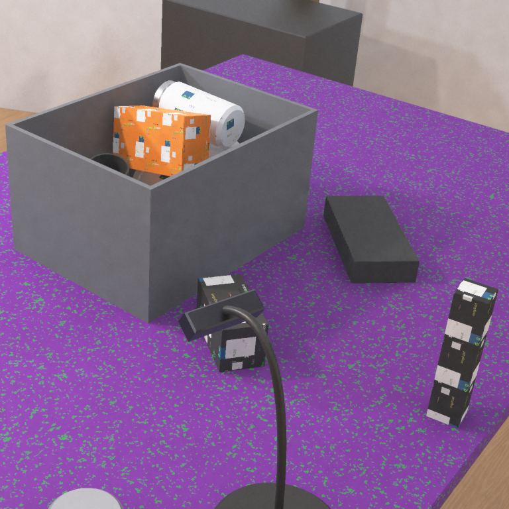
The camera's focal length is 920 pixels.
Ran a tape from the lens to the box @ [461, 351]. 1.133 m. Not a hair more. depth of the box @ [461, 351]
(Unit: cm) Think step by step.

Distance = 113.3 cm (as stated)
So the depth is 113.3 cm.
